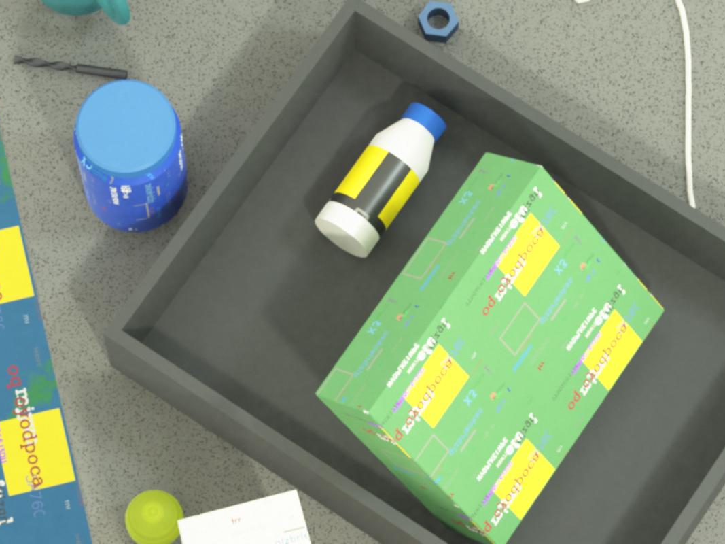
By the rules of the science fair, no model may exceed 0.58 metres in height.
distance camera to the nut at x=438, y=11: 2.47 metres.
